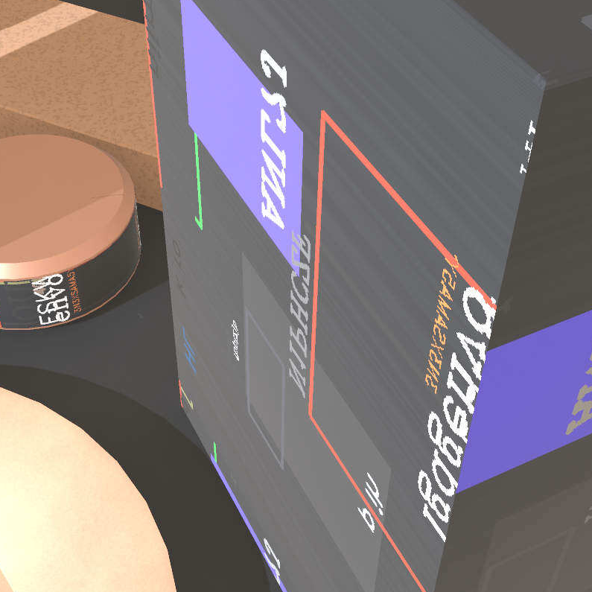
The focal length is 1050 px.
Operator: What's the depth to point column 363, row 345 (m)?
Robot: 0.203 meters.
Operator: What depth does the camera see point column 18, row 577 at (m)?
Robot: 0.324 meters.
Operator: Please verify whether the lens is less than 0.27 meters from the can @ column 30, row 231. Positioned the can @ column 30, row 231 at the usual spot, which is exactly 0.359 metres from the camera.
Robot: No.
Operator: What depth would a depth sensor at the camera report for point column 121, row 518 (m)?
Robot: 0.3 meters.
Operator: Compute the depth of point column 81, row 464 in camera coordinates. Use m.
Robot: 0.313 meters.
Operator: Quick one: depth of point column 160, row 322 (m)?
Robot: 0.375 meters.
